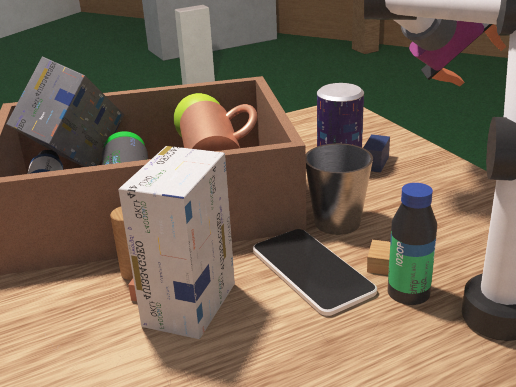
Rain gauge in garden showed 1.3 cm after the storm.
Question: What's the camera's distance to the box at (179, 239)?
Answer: around 60.7 cm

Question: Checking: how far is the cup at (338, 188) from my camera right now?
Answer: around 77.9 cm

